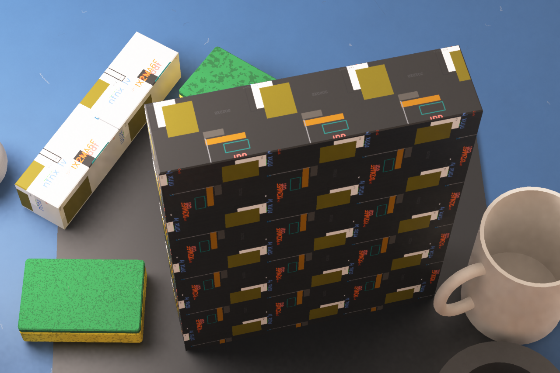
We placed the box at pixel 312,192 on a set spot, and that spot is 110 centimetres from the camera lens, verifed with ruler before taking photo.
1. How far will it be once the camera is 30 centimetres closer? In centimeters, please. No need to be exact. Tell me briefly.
It works out to 80 centimetres.
